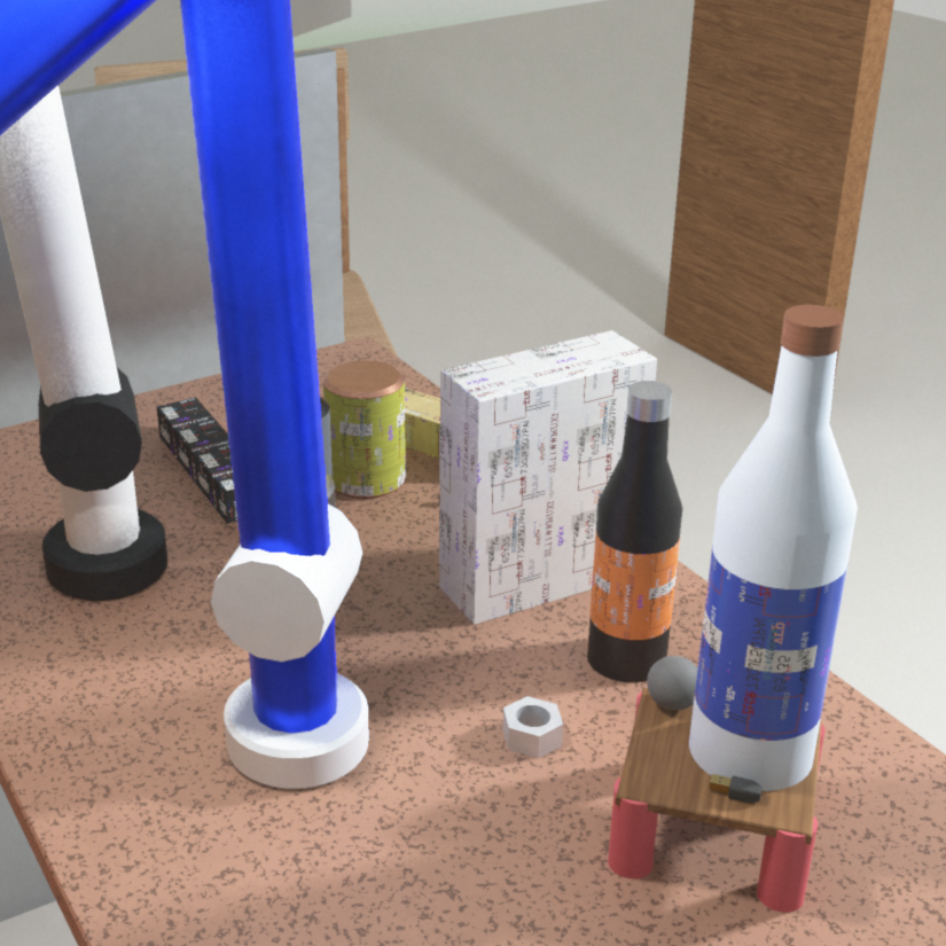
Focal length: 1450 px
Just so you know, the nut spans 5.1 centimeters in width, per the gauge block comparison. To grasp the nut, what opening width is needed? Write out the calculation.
Physical size = 5.1 cm (your figure)
So the width is 5.1 cm.
